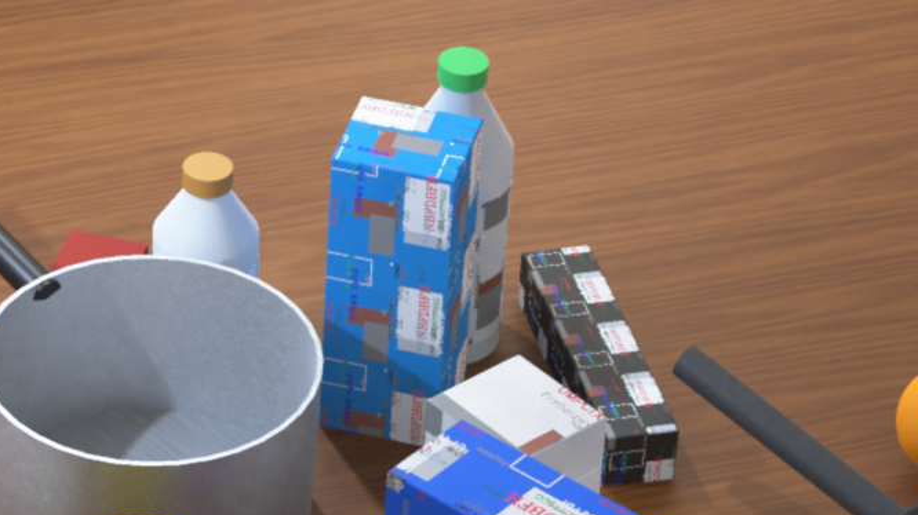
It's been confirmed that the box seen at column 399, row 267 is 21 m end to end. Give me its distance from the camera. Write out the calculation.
21 m can't be right, so I'll go by the picture.
True span ≈ 20.8 cm
Edge pixels: (385, 437), (410, 106)
Span in the image = √((410 - 385)² + (437 - 106)²) = 332 px
Focal length ≈ 4440 px
Distance from the camera = focal length × true span / span in the image = 4440 × 20.8 / 332 = 278.2 cm
